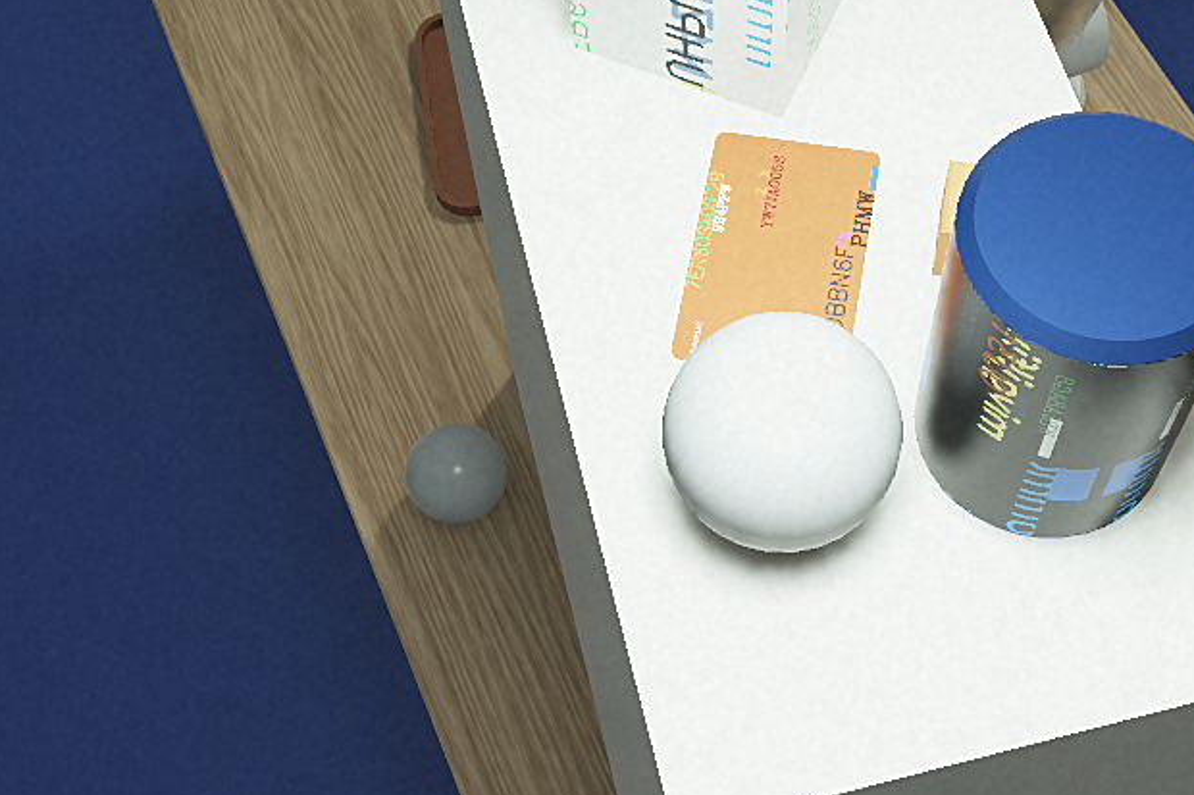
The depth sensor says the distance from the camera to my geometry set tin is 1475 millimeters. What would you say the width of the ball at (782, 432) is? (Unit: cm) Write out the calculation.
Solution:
Depth ~ 48.6 cm
Endpoints: (663, 432), (902, 432)
Apparent size = 902 - 663 = 239 px
Focal length ~ 1810 px
Actual size = depth * apparent size / focal length = 48.6 * 239 / 1810 = 6.4 cm
